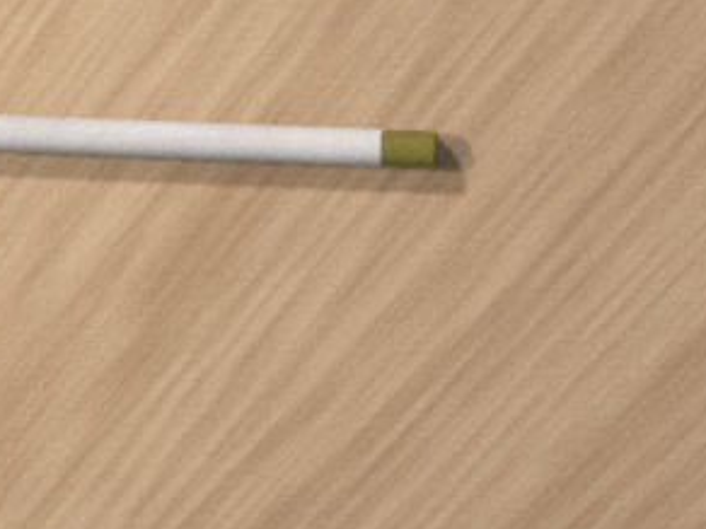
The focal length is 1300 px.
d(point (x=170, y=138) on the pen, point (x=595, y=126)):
4.3 inches
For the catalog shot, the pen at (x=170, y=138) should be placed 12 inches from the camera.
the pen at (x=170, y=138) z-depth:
13.2 inches
